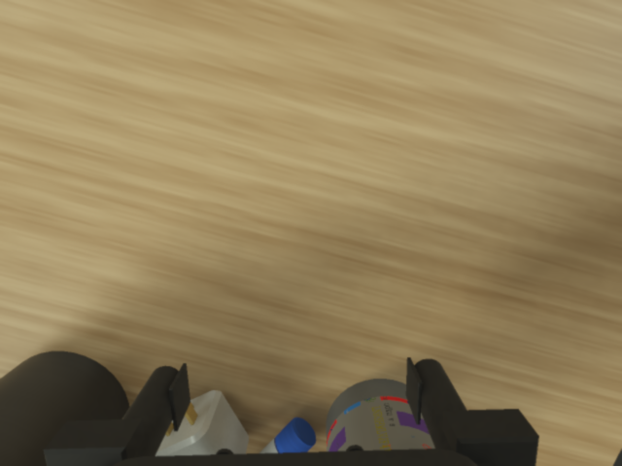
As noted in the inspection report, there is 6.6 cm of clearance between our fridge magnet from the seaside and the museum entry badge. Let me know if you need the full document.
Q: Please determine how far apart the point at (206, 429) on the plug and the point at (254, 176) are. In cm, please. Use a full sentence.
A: The Euclidean distance from the point at (206, 429) on the plug to the point at (254, 176) measures 11.3 cm.
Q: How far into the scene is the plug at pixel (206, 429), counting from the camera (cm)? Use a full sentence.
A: Seen from the camera, the plug at pixel (206, 429) lies at a depth of 17.8 cm.
